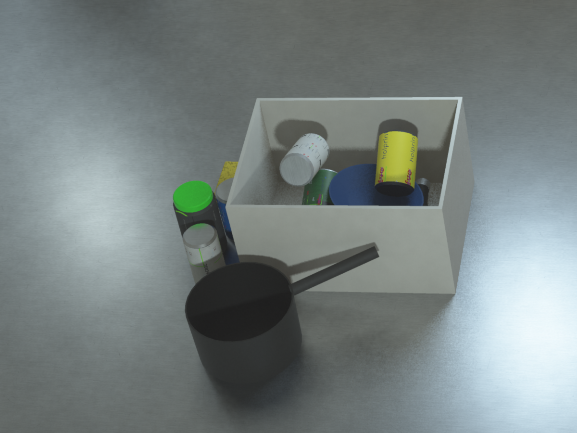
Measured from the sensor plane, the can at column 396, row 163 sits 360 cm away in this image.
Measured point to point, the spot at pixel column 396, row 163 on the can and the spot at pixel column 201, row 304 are 43 cm apart.
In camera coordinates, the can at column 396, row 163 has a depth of 360 cm.
